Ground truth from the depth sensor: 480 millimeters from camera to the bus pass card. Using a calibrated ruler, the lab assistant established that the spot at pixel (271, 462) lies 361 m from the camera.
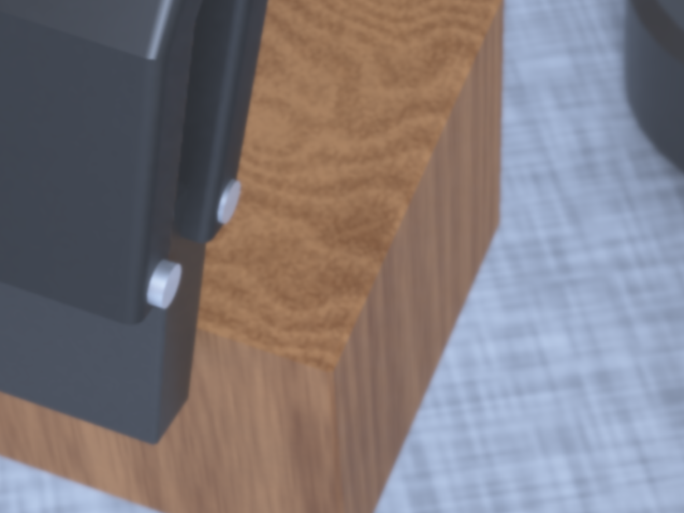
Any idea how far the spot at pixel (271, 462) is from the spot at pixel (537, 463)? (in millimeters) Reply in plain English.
It comes to 252 millimeters.
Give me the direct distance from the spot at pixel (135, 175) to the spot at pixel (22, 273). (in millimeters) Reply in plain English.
Around 19 millimeters, point to point.
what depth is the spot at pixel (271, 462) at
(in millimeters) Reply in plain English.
That 361 m doesn't fit this picture. I'd estimate 361 millimeters.
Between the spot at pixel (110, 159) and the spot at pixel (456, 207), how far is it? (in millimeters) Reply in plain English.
It comes to 83 millimeters.
